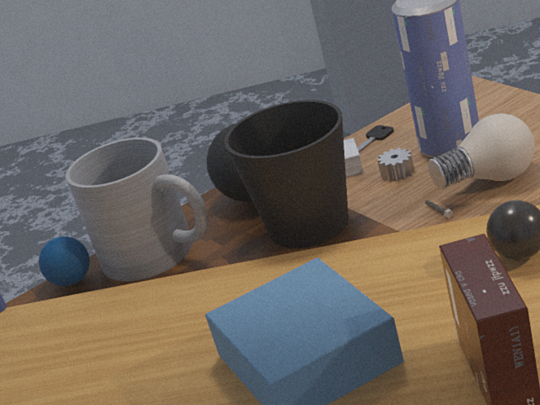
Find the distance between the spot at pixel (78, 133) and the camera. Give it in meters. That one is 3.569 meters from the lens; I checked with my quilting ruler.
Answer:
3.569 meters
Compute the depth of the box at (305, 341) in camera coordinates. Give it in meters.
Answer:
Approx. 0.616 meters
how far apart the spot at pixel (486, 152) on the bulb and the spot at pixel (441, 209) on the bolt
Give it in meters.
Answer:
Approx. 0.056 meters
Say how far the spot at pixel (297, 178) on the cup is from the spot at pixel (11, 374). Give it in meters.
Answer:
Approx. 0.248 meters
